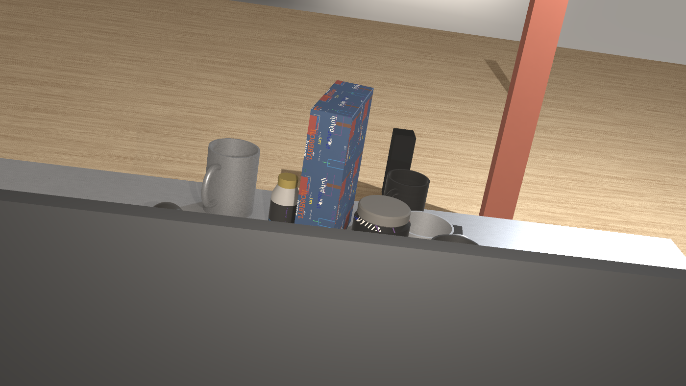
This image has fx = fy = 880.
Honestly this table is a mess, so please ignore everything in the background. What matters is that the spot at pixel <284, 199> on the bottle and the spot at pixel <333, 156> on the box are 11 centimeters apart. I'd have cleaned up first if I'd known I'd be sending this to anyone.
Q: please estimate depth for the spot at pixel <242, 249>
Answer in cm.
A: 60.7 cm.
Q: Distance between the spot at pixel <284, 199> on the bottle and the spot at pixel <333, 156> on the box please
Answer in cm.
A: 11 cm.
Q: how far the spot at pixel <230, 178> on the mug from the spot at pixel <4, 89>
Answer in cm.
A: 218.4 cm.
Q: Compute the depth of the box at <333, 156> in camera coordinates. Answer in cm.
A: 103.7 cm.
